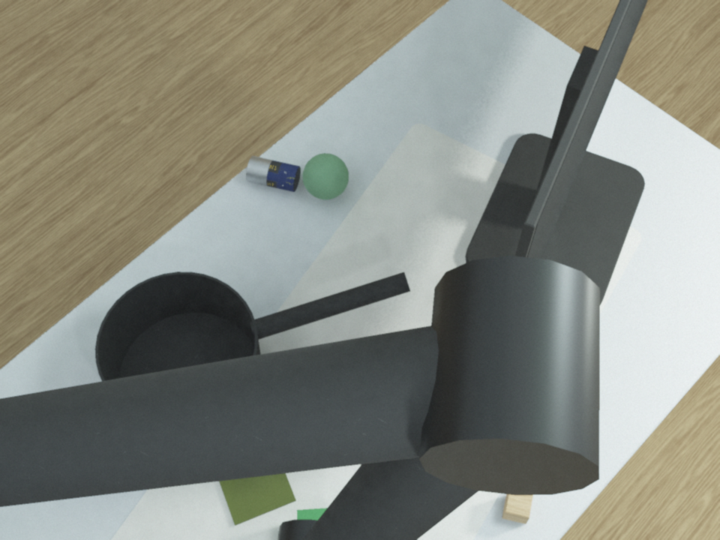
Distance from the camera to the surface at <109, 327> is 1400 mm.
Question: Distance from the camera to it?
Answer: 1400 mm

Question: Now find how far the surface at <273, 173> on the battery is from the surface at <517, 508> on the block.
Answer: ~635 mm

